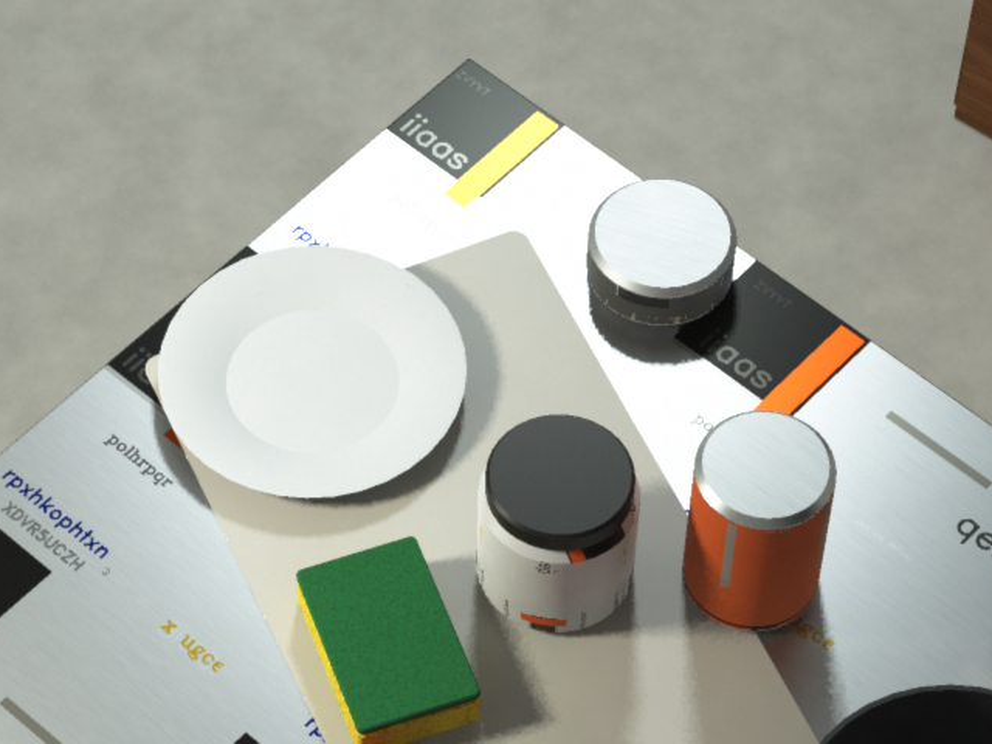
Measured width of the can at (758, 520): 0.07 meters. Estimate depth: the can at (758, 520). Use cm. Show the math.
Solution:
Real size = 7.0 cm (as stated)
Endpoints: (688, 510), (827, 530)
Apparent size = sqrt((827 - 688)^2 + (530 - 510)^2) = 140 px
Focal length: about 3610 px
Depth = focal length * real size / apparent size = 3610 * 7.0 / 140 = 180.5 cm
